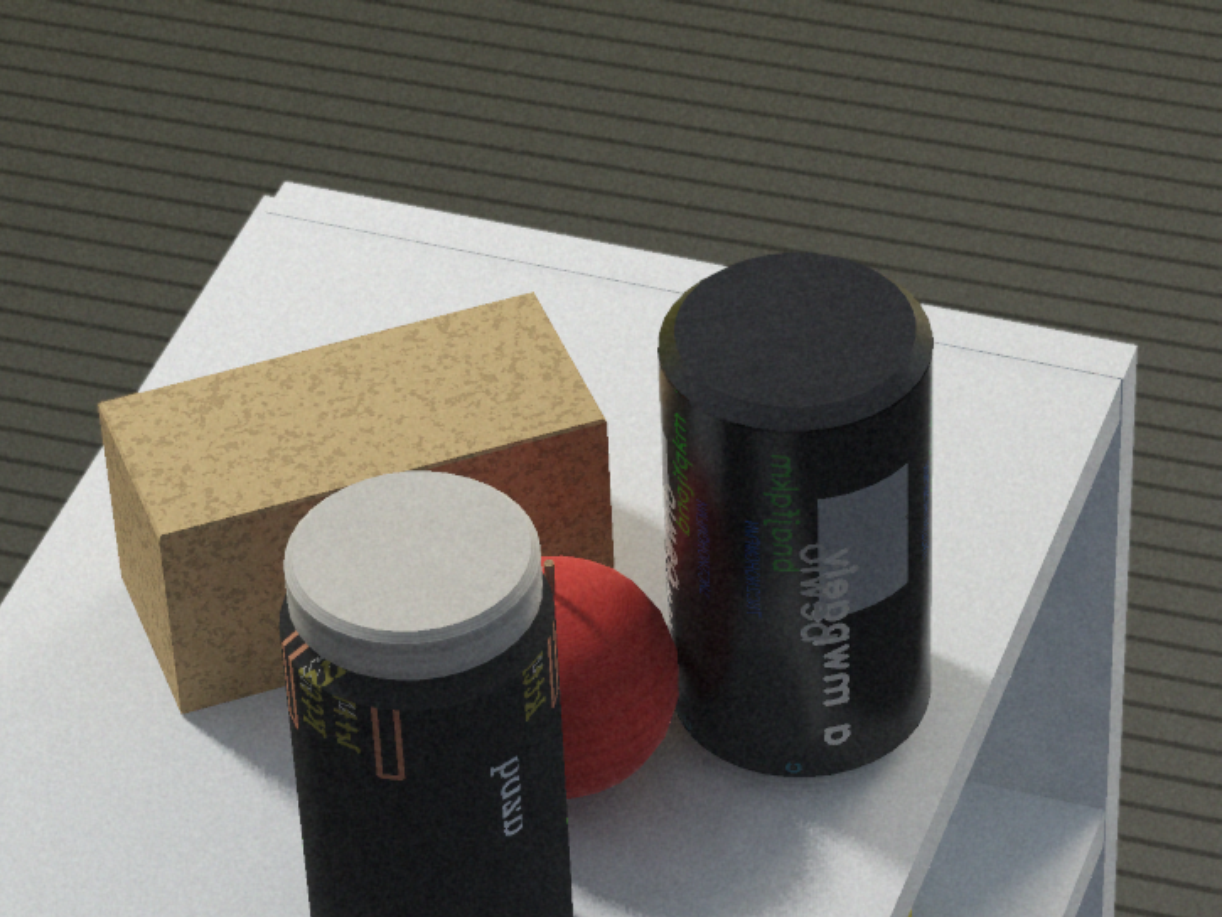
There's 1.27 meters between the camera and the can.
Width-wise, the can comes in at 0.07 meters.
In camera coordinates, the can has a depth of 1.27 meters.
